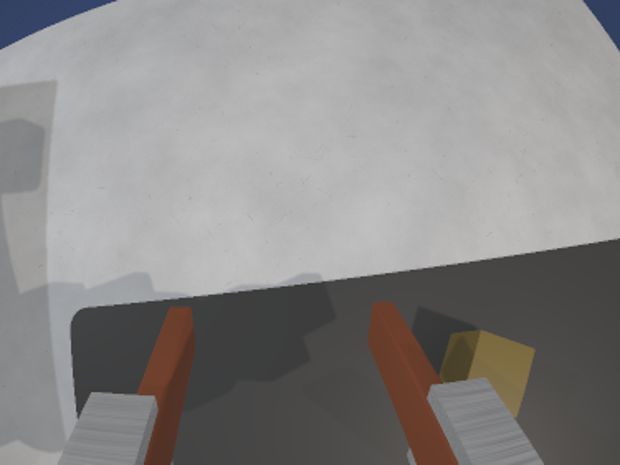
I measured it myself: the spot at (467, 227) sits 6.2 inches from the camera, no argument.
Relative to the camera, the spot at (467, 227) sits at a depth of 6.2 inches.
